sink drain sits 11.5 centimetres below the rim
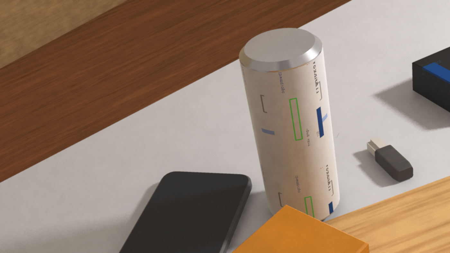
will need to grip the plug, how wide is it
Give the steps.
Distance from the camera ≈ 47.9 cm
Endpoints: (382, 167), (397, 151)
Size in the image = √((397 - 382)² + (167 - 151)²) = 22 px
Focal length ≈ 630 px
True size = distance from the camera × size in the image / focal length = 47.9 × 22 / 630 = 1.7 cm
